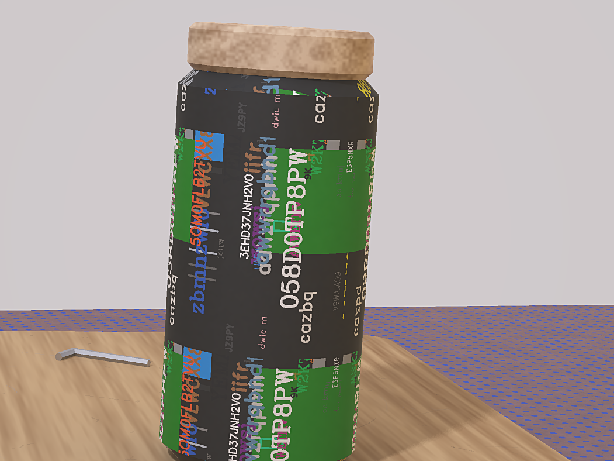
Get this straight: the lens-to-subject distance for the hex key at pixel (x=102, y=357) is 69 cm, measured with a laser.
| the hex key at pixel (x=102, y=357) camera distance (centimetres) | 69 |
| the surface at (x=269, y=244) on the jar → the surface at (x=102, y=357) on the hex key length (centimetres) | 20 |
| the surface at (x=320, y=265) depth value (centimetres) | 52 |
